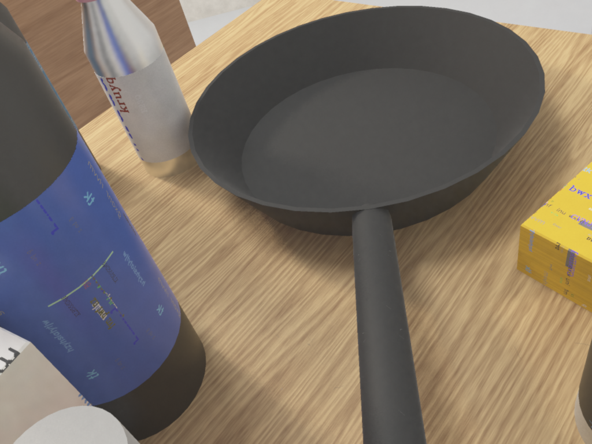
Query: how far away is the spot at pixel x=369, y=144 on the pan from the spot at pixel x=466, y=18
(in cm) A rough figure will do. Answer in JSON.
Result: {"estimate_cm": 13}
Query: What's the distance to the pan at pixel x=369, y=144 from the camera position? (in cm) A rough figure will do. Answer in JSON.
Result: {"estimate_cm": 41}
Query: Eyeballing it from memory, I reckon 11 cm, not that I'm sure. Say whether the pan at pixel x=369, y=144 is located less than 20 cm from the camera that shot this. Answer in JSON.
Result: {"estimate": false}
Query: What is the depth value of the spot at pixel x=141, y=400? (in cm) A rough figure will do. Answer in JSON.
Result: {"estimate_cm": 27}
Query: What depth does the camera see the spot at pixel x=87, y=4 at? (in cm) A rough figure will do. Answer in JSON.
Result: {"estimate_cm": 36}
